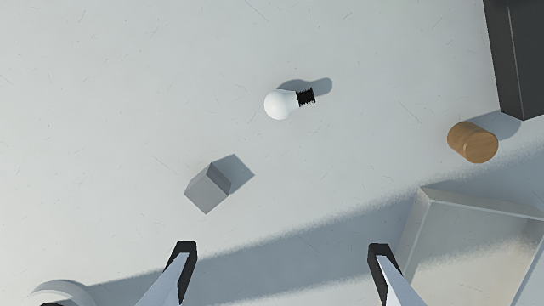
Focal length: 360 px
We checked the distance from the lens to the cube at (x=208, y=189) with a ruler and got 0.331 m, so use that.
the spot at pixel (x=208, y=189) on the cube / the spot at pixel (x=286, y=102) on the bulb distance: 0.105 m
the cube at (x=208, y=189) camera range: 0.331 m
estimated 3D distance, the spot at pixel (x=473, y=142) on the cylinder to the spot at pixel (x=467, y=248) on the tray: 0.136 m
